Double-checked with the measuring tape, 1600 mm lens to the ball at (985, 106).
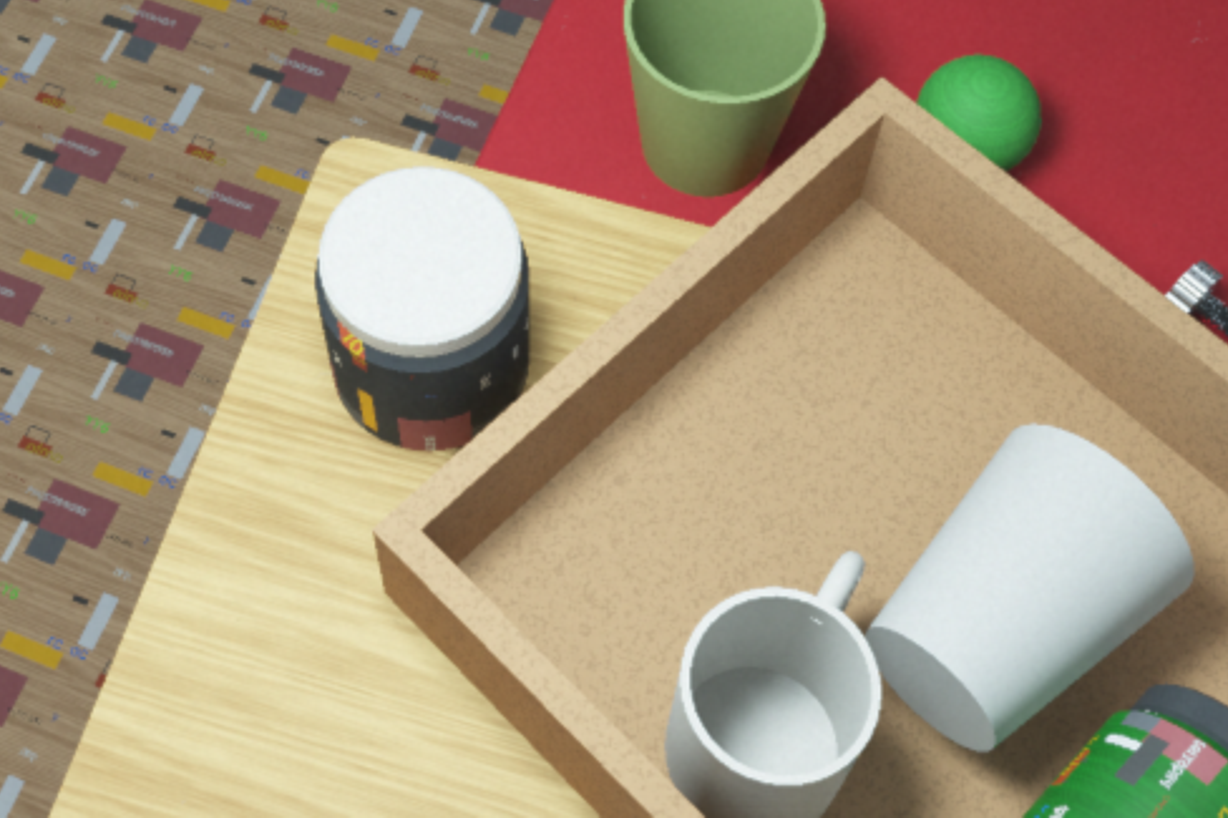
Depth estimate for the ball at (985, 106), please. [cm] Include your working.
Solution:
Depth = 160.0 cm (given)
There's nothing to calculate: the depth is 160.0 cm.
